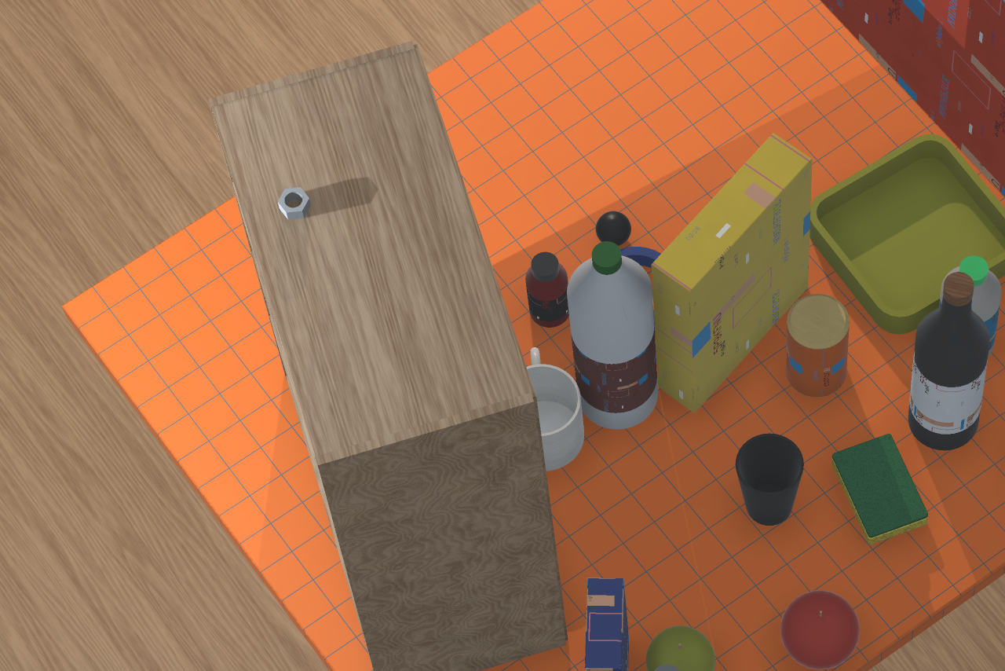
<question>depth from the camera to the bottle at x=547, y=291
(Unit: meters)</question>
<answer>3.54</answer>
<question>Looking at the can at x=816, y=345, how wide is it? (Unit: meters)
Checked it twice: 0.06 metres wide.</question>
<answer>0.06</answer>
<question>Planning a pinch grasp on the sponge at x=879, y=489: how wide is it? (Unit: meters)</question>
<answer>0.07</answer>
